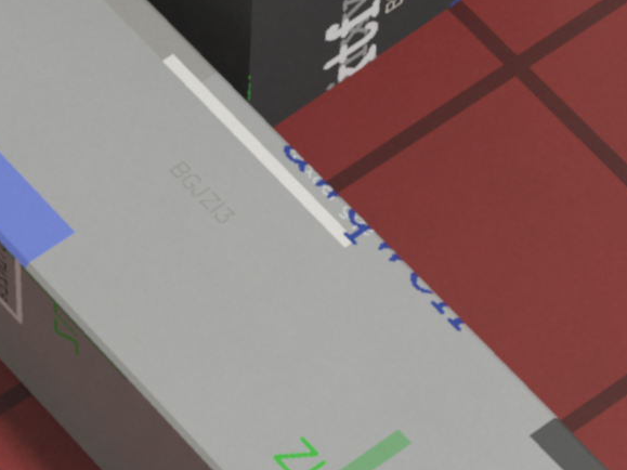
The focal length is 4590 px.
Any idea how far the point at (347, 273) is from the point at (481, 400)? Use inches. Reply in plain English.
The segment joining the point at (347, 273) and the point at (481, 400) has a length of 1.1 inches.

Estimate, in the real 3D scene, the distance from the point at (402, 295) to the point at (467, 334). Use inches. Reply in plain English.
From the point at (402, 295) to the point at (467, 334) it is 0.4 inches.

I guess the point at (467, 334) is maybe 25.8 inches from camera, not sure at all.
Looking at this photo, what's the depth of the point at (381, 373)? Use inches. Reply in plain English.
The point at (381, 373) is at a depth of 26.1 inches.

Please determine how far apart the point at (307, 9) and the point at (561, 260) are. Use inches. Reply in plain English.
Measured point to point, the point at (307, 9) and the point at (561, 260) are 2.2 inches apart.

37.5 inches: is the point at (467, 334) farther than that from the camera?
no

